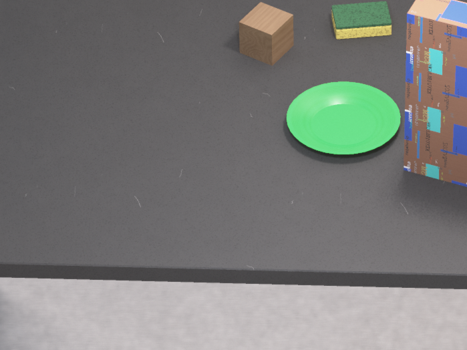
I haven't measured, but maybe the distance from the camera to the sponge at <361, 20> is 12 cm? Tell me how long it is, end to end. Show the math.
Depth ≈ 448.1 cm
Endpoints: (333, 22), (390, 17)
Size in pixels = √((390 − 333)² + (22 − 17)²) = 57 px
Focal length ≈ 2860 px
True size = depth × size in pixels ÷ focal length = 448.1 × 57 ÷ 2860 = 8.9 cm
